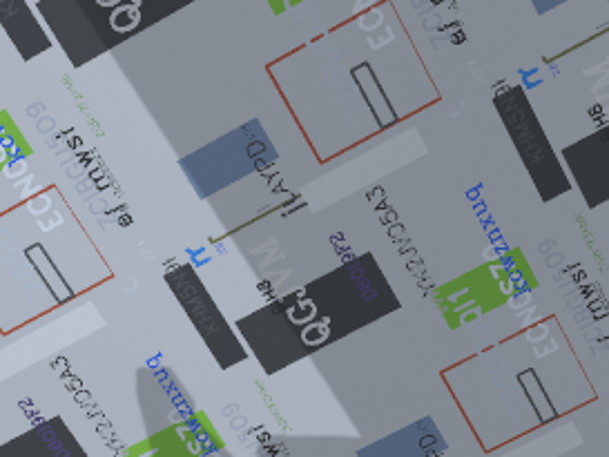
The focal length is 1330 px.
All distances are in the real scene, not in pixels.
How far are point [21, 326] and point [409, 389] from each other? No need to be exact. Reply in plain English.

That's roughly 2 inches.

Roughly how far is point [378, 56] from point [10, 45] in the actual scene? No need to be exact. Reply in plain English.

Around 2 inches, point to point.

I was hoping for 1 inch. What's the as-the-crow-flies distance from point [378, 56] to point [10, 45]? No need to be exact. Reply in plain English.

The distance is about 2 inches.

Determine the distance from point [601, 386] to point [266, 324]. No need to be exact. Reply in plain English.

Straight line: 2 inches.

